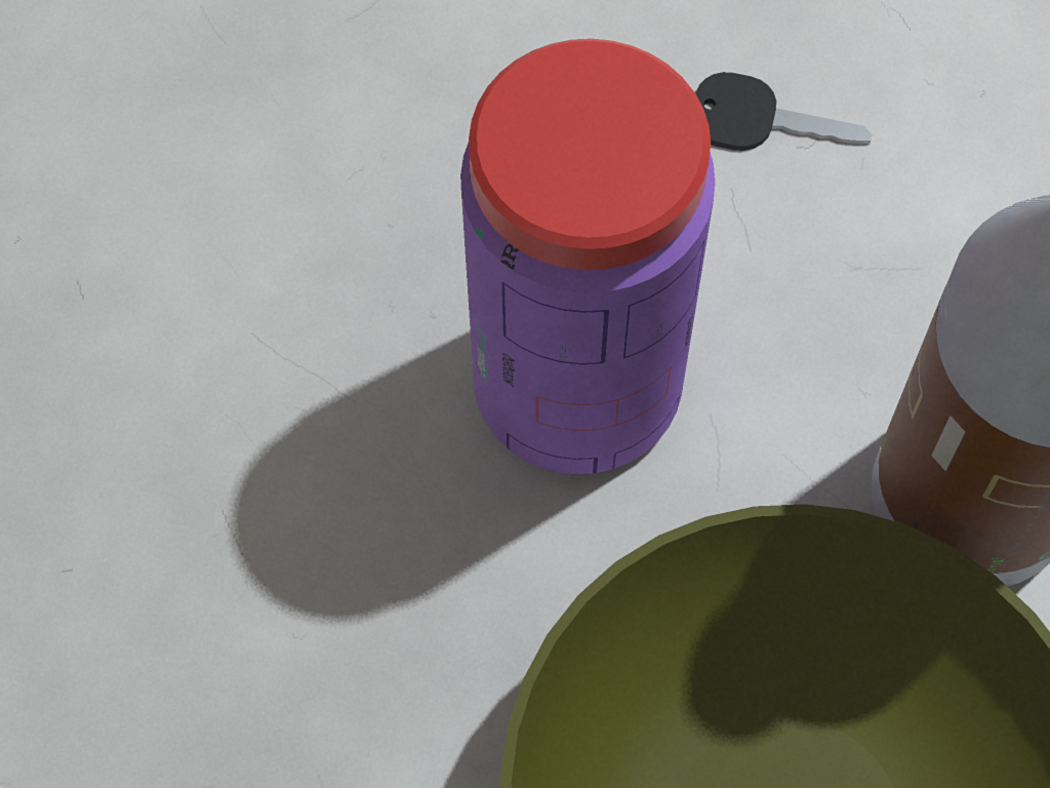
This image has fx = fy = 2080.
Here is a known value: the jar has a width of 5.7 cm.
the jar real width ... 5.7 cm
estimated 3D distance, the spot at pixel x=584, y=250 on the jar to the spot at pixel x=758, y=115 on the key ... 18.5 cm
